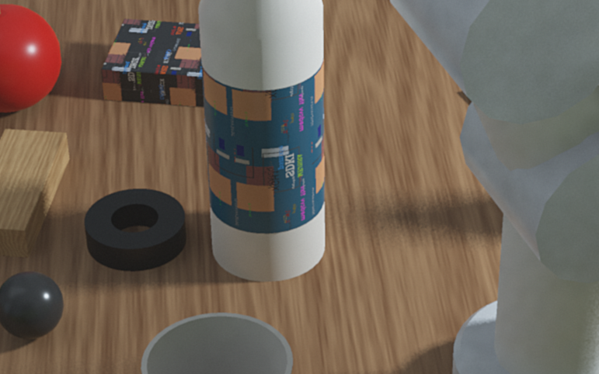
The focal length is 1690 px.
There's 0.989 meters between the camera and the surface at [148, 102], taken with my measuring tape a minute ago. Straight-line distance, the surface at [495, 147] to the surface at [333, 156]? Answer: 0.263 meters.
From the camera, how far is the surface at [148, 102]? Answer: 0.989 meters.
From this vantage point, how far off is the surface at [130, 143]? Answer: 0.957 meters.
